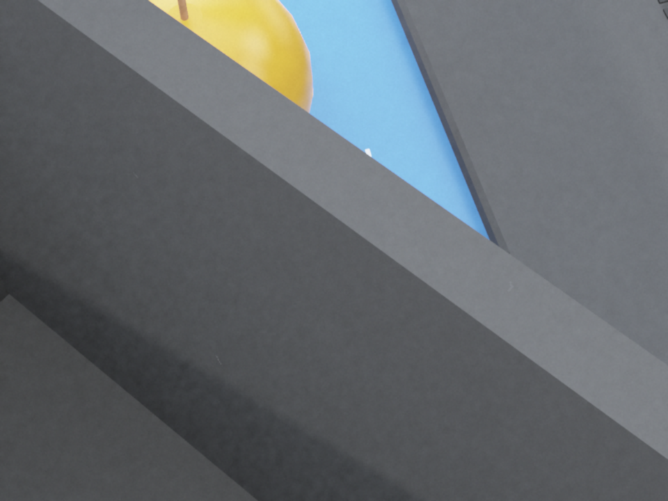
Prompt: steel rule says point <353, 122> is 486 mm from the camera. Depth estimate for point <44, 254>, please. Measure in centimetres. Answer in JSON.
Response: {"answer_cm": 37.5}

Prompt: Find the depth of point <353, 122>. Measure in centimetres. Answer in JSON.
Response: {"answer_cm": 48.6}

